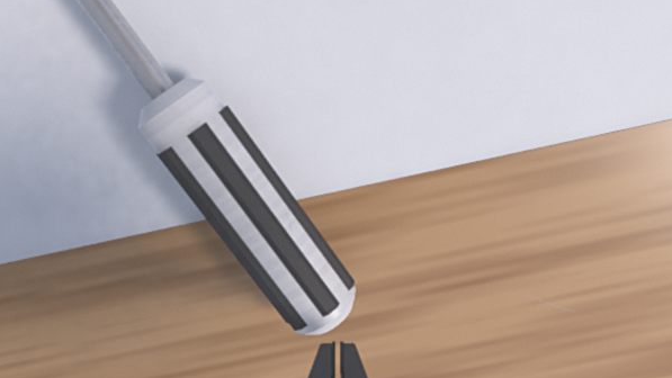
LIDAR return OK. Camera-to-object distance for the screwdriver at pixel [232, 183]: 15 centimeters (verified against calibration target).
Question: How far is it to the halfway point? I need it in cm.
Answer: 7.5 centimeters

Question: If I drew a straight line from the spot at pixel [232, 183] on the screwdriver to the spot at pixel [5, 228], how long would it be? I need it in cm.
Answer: 6.8 centimeters

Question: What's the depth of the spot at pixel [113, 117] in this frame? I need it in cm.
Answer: 16.6 centimeters

